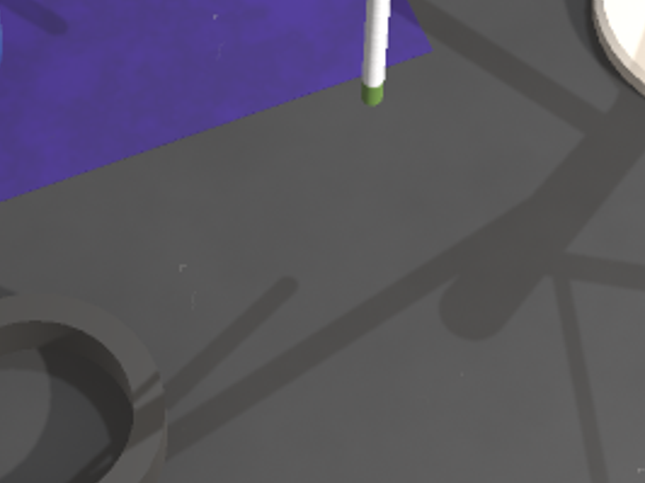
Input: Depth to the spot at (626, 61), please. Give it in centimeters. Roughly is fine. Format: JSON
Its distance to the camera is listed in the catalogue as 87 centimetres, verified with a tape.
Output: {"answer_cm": 87}
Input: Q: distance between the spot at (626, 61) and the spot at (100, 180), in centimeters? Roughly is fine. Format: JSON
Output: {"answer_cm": 19}
